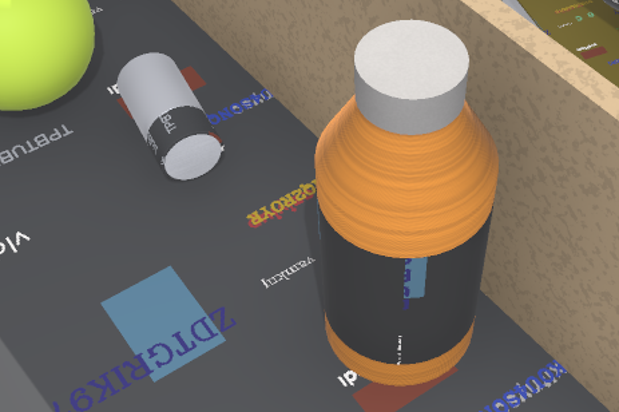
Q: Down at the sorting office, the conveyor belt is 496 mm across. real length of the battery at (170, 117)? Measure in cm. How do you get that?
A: Distance from the camera: about 40.0 cm
Edge pixels: (134, 59), (203, 174)
Apparent size = sqrt((203 - 134)^2 + (174 - 59)^2) = 134 px
Focal length: about 1000 px
True size = distance from the camera * apparent size / focal length = 40.0 * 134 / 1000 = 5.4 cm
